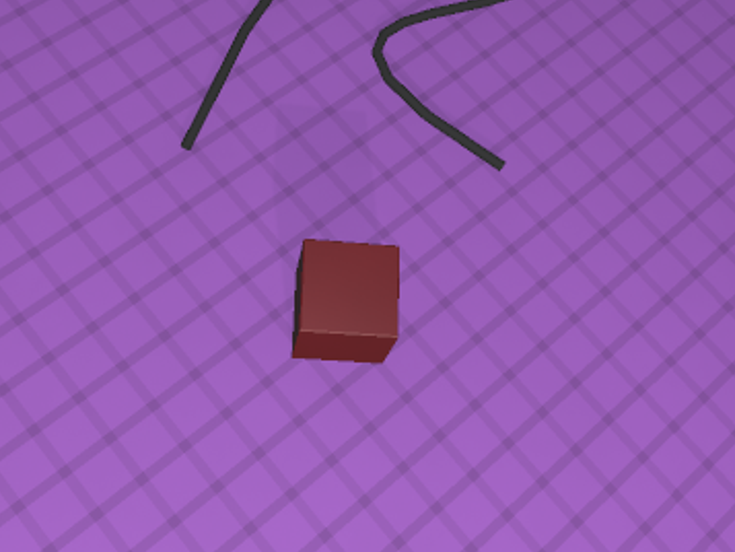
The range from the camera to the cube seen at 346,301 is 0.353 m.
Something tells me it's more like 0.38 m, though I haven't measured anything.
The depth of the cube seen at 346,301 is 0.353 m.
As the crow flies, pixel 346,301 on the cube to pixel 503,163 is 0.113 m.
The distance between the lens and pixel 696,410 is 0.399 m.
